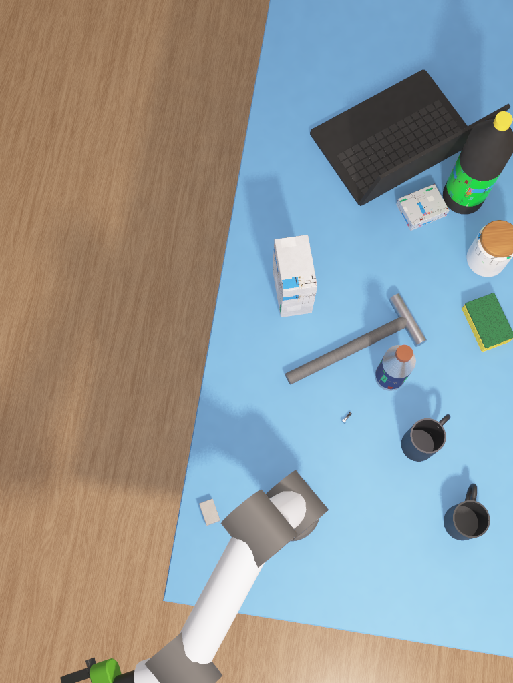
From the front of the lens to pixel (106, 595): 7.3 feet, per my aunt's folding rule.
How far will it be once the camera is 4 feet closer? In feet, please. 3.3 feet
